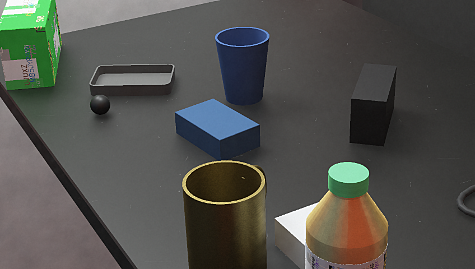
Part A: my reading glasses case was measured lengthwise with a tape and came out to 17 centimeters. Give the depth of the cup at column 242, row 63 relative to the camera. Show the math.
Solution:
Actual span ≈ 10.4 cm
Edge pixels: (242, 27), (242, 105)
Apparent span = 105 - 27 = 78 px
Focal length ≈ 800 px
Distance = focal length · actual span / apparent span = 800 · 10.4 / 78 = 106.7 cm
